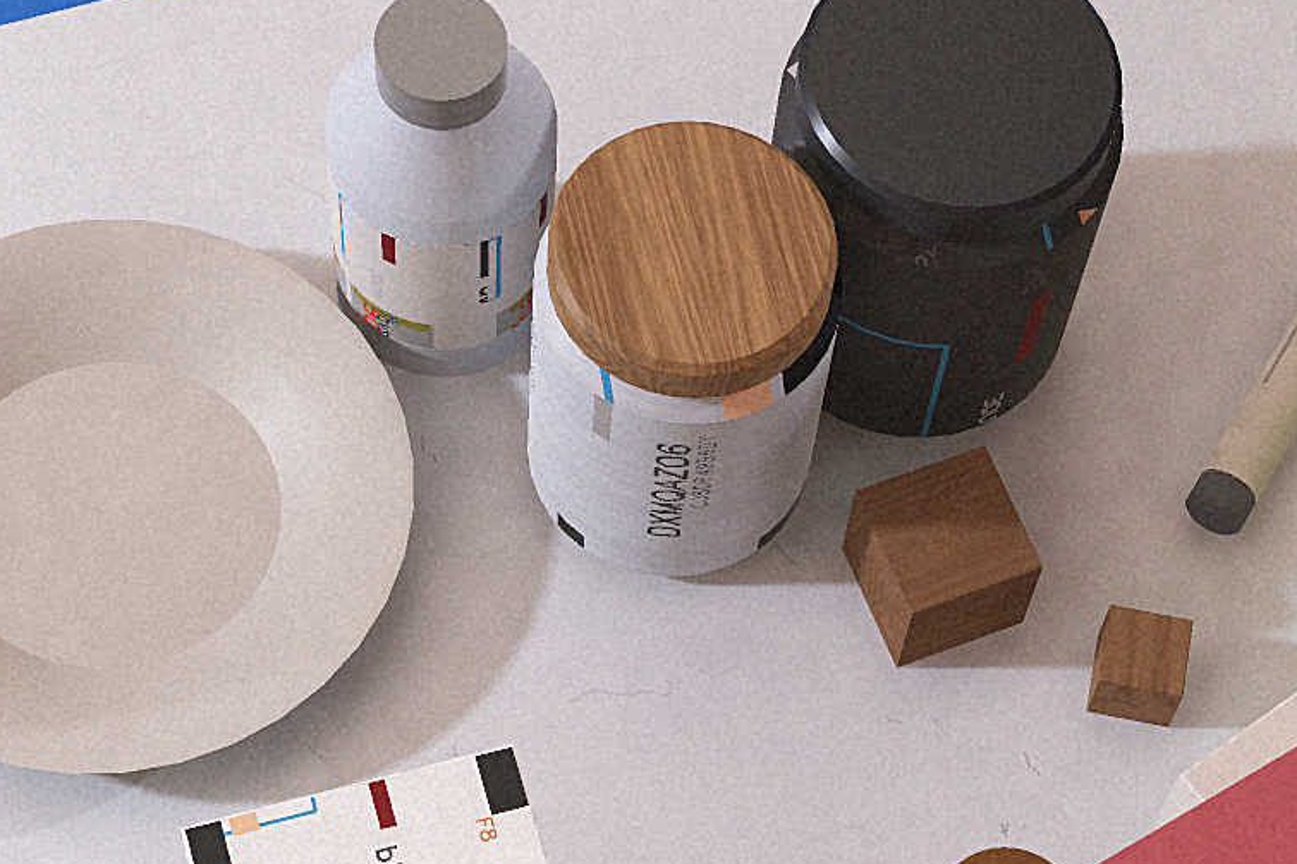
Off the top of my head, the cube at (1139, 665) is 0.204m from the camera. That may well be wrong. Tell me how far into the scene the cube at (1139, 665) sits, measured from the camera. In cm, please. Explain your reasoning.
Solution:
Actual size ≈ 2.2 cm
Endpoints: (1095, 657), (1184, 674)
Size in pixels = √((1184 − 1095)² + (674 − 657)²) = 91 px
Focal length ≈ 3580 px
Depth = focal length × actual size / size in pixels = 3580 × 2.2 / 91 = 86.5 cm
